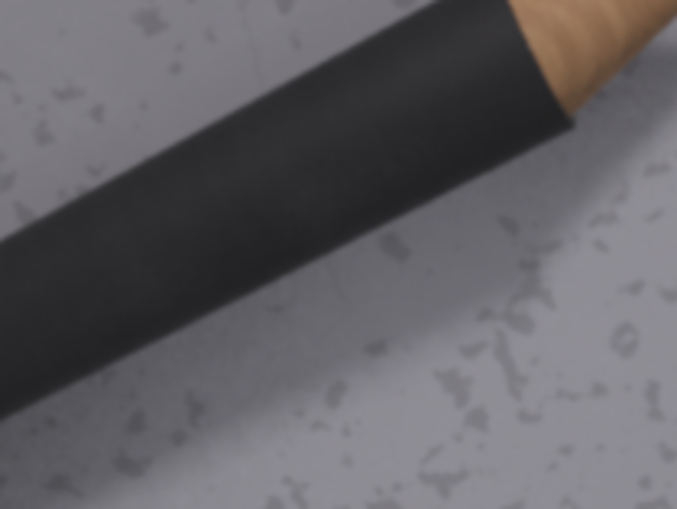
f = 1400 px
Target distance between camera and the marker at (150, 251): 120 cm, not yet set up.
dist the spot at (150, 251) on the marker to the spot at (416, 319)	3.5 cm
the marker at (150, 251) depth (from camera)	14.5 cm
